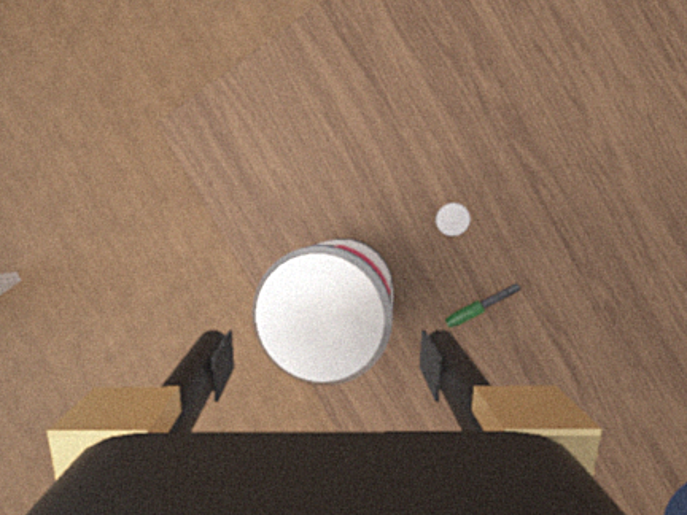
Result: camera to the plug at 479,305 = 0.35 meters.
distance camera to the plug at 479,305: 0.35 meters
